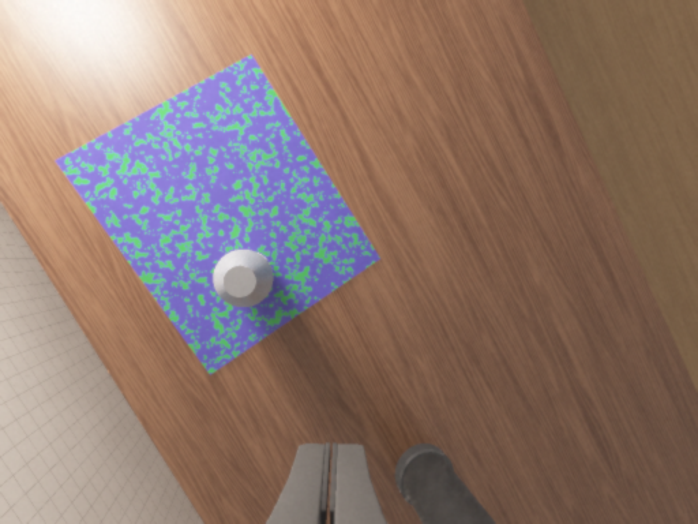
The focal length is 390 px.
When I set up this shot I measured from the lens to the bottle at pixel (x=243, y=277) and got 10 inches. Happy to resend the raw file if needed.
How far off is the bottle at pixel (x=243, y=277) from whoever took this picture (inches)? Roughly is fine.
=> 10 inches
